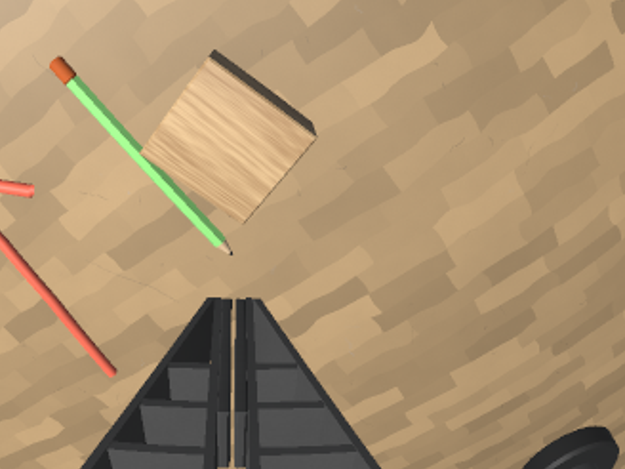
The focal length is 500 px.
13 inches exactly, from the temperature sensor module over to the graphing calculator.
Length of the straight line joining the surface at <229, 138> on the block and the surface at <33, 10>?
It's about 4 inches.

